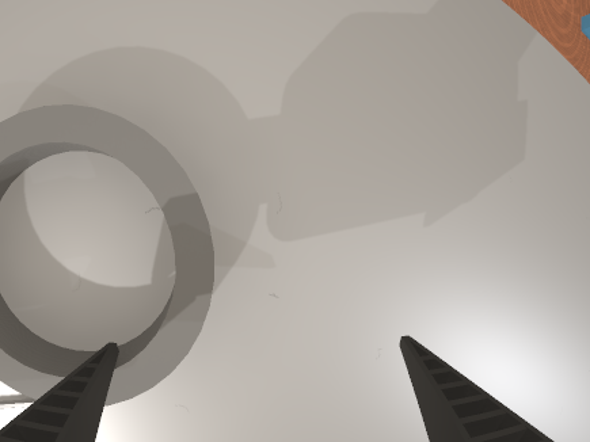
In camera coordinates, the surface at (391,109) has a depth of 15.4cm.
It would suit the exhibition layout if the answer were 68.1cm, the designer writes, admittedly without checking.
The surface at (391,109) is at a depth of 15.4cm.
